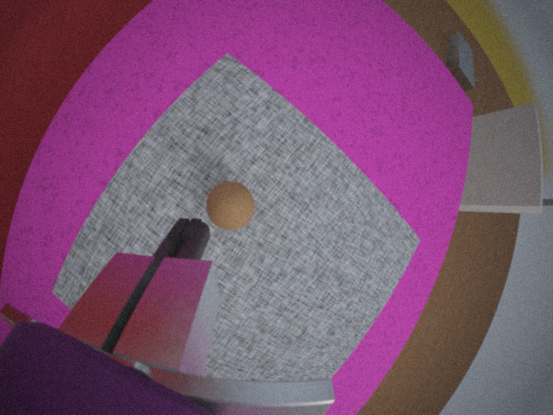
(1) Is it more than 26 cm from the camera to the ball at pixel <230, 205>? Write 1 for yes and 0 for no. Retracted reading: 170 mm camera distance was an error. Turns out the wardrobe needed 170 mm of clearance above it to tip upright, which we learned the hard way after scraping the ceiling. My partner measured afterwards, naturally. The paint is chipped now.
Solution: 0.
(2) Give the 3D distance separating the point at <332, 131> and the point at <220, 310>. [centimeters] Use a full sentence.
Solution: The 3D distance between the point at <332, 131> and the point at <220, 310> comes to 23.5 cm.
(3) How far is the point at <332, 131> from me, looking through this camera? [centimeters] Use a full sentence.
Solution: The camera depth at the point at <332, 131> is 25.9 cm.
